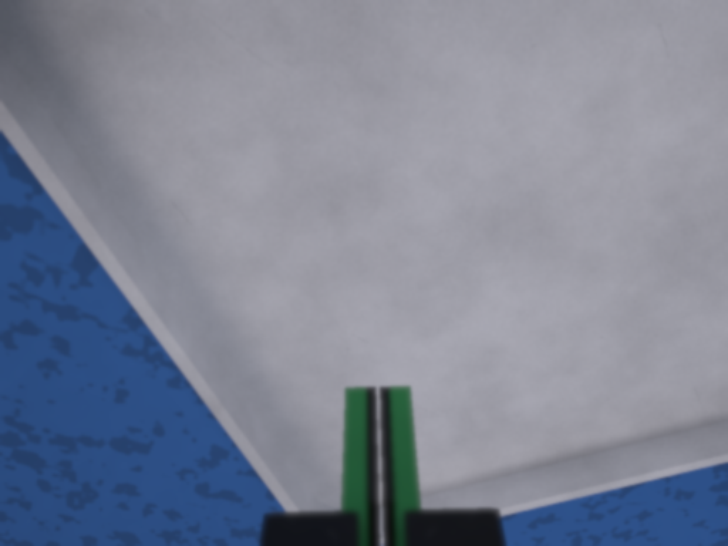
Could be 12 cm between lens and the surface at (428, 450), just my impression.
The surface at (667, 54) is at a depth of 18.7 cm.
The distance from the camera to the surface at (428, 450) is 28.6 cm.
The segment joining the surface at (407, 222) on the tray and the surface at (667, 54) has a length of 9.2 cm.
